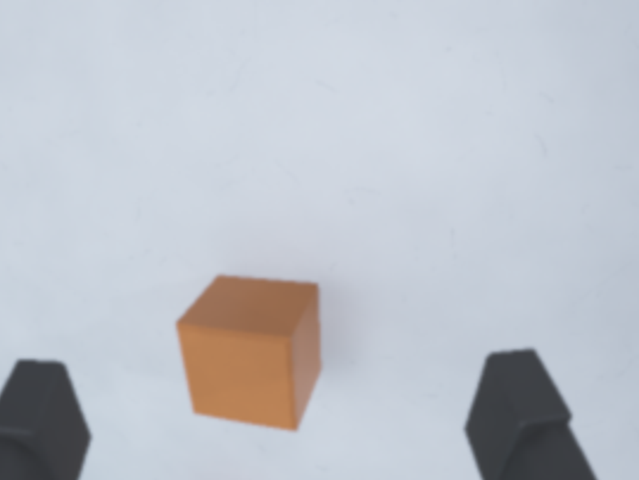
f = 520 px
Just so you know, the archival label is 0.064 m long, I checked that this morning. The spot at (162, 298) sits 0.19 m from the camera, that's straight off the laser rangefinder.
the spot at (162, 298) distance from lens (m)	0.19
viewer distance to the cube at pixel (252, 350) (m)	0.144
